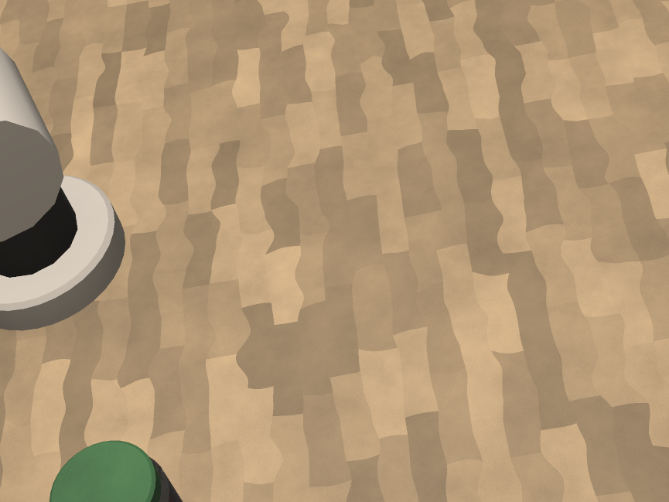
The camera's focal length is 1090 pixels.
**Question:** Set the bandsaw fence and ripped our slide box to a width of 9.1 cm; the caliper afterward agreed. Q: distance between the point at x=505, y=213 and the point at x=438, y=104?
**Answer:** 14.1 cm.

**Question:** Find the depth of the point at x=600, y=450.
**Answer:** 72.2 cm.

